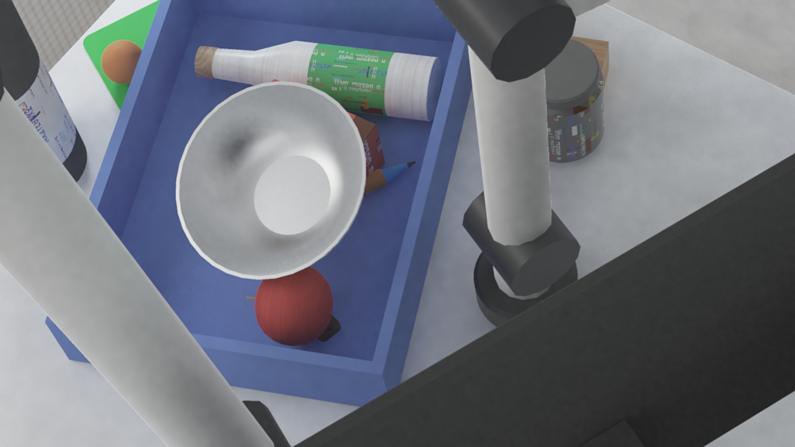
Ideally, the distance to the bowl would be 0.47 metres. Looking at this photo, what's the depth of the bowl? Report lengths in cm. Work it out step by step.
True size ≈ 17.5 cm
Edge pixels: (199, 253), (343, 109)
Size in the image = √((343 - 199)² + (253 - 109)²) = 204 px
Focal length ≈ 1720 px
Depth = focal length × true size / size in the image = 1720 × 17.5 / 204 = 147.5 cm
